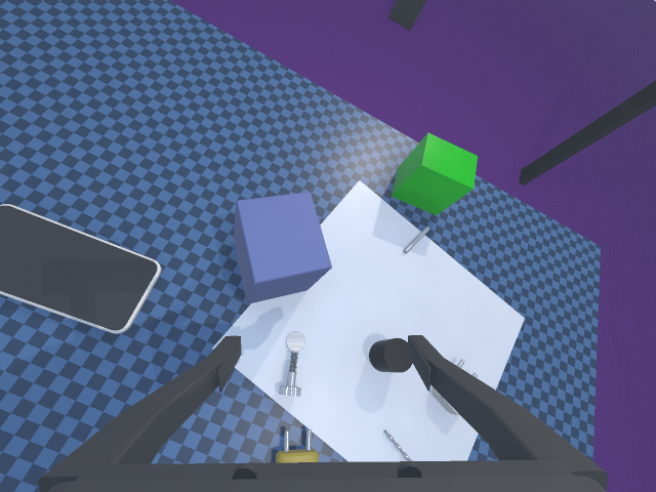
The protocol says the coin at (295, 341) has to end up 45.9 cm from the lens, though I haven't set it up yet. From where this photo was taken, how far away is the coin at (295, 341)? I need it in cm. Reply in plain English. It's roughly 31.4 cm from the lens.
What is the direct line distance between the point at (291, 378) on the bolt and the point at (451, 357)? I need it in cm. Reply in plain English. It comes to 17.8 cm.
